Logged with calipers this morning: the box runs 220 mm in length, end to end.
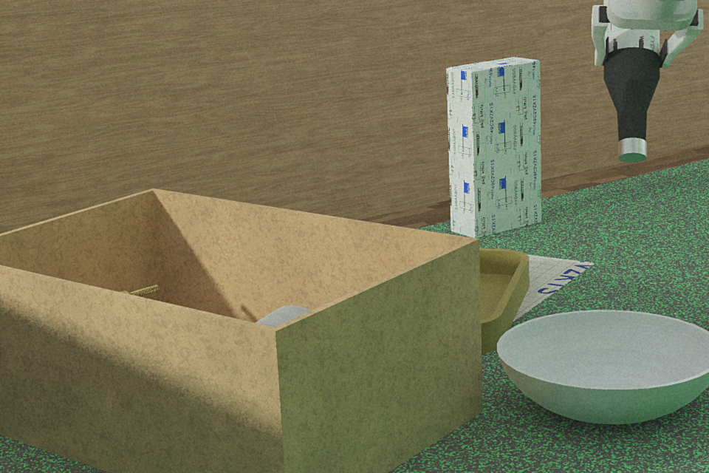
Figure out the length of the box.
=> 220 mm.
